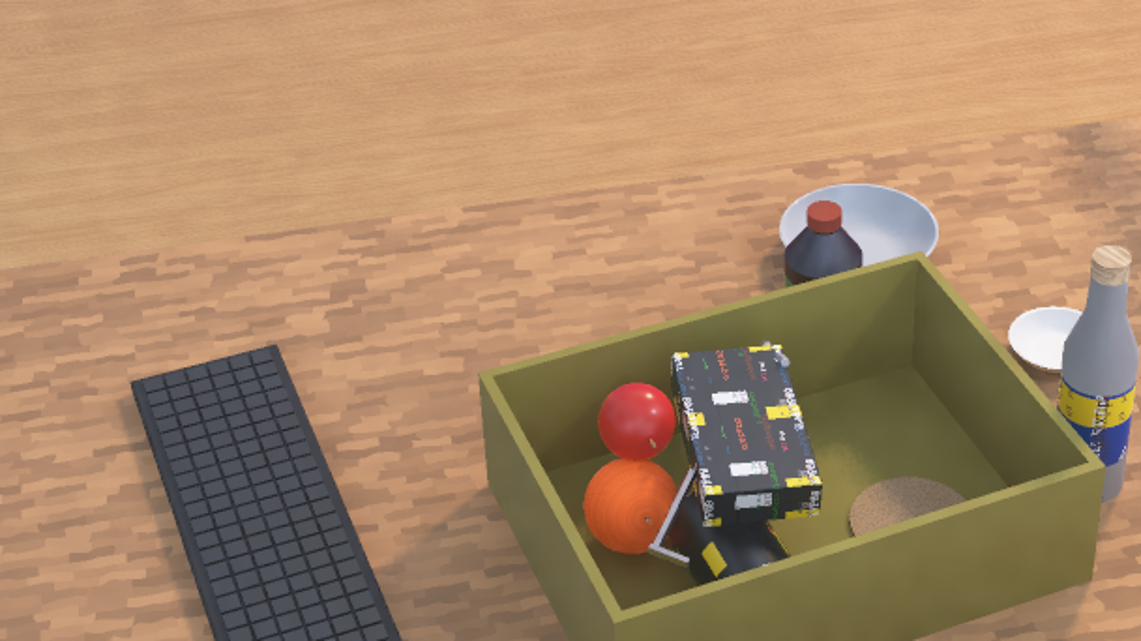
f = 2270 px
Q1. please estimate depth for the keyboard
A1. 6.1 ft

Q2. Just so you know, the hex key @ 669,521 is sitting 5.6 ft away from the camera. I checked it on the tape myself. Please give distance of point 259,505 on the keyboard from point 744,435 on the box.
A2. 1.3 ft

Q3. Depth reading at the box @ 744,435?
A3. 5.8 ft

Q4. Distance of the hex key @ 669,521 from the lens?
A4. 5.6 ft

